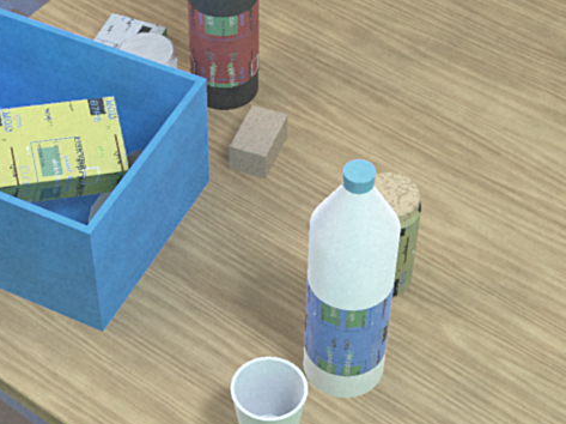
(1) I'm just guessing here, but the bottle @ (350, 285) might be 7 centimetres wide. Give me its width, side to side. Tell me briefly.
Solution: Just about 8 centimetres.
